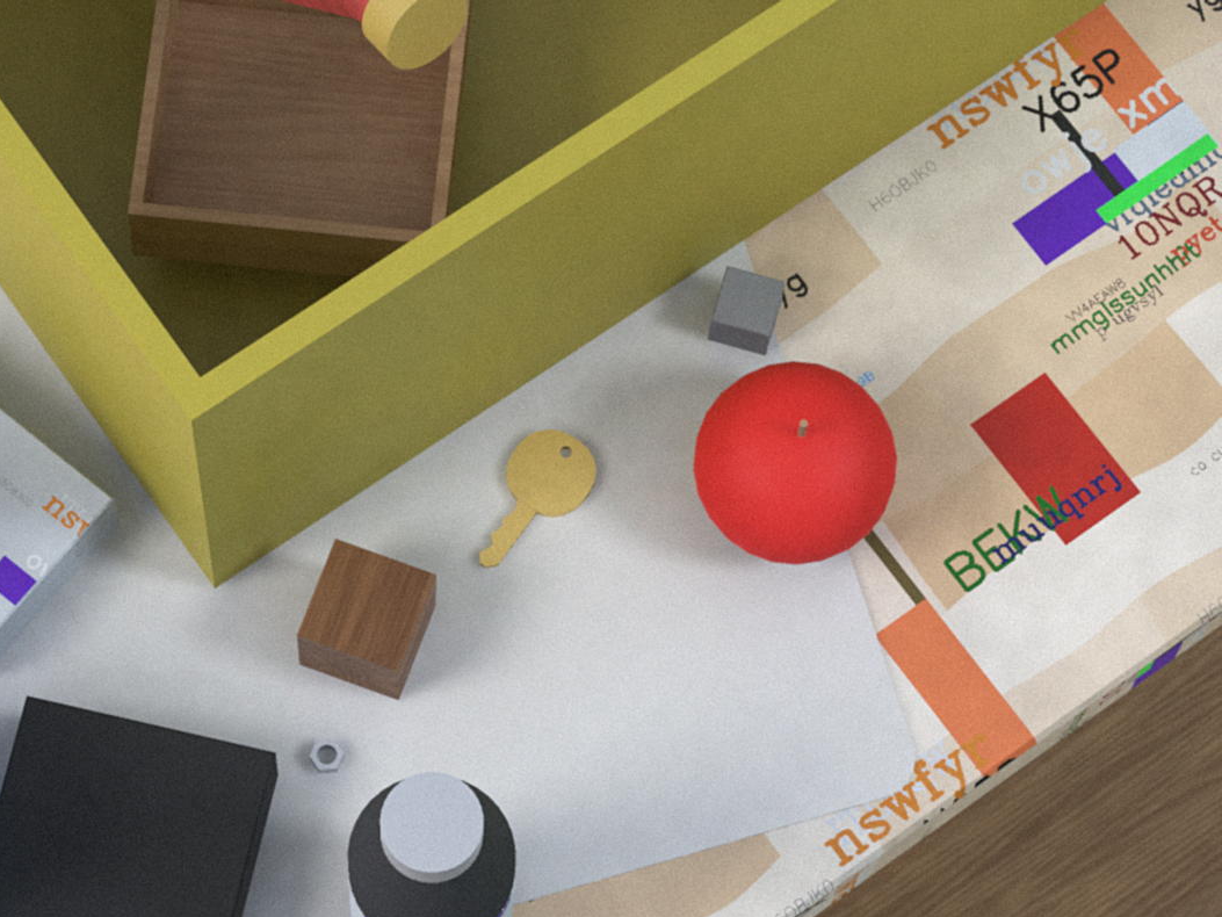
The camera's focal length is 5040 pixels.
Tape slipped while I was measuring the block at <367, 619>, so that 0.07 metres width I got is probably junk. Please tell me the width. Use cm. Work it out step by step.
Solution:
Distance from the camera ≈ 158.7 cm
Edges: (311, 599), (421, 639)
Span in pixels = √((421 − 311)² + (639 − 599)²) = 117 px
Real span = distance from the camera × span in pixels / focal length = 158.7 × 117 / 5040 = 3.7 cm
